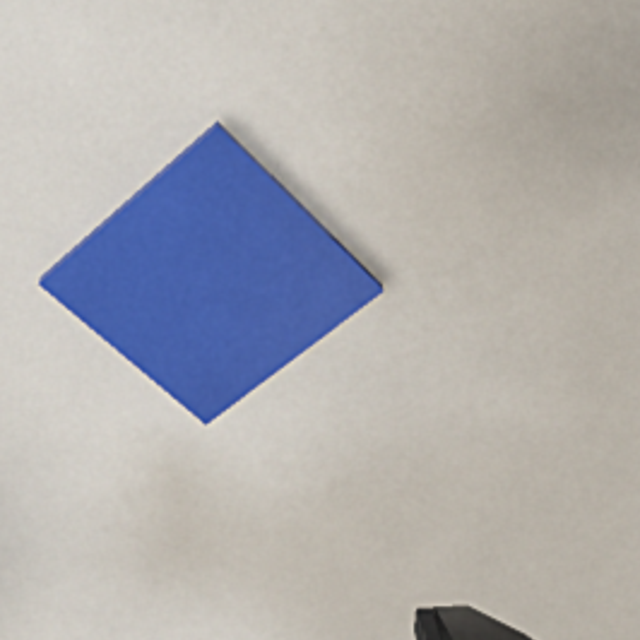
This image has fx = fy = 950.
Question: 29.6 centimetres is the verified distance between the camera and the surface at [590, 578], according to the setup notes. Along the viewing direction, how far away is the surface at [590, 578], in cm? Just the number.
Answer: 29.6

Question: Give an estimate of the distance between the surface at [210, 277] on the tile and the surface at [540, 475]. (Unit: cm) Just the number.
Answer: 10.9

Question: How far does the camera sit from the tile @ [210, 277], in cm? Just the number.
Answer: 22.3

